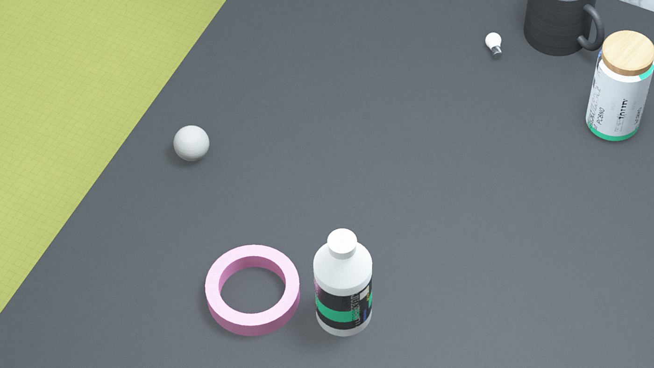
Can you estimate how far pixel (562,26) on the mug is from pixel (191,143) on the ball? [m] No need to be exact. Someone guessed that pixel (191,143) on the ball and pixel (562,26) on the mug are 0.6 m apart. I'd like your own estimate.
0.5 m
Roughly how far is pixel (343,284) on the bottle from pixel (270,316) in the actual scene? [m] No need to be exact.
0.1 m
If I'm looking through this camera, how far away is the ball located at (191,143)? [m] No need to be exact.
1.7 m
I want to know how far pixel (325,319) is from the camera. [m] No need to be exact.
1.6 m
